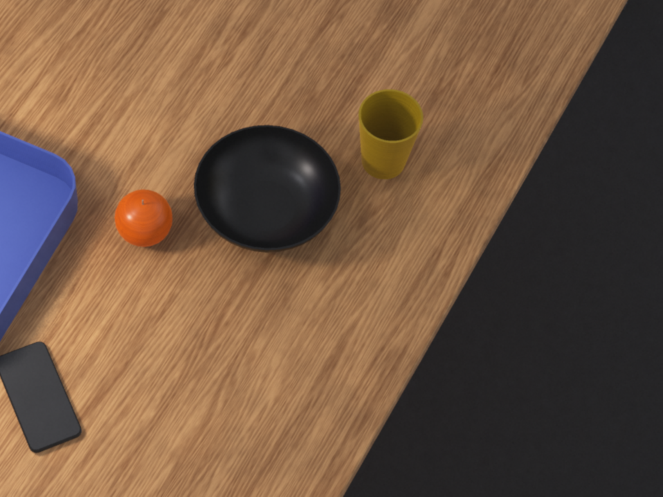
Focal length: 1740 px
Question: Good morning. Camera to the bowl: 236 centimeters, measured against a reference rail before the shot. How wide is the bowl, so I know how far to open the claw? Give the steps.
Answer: Distance from the camera = 236.0 cm (given)
Opposite edges: (194, 188), (340, 188)
Span in the image = 340 − 194 = 146 px
Real span = distance from the camera × span in the image ÷ focal length = 236.0 × 146 ÷ 1740 = 19.8 cm
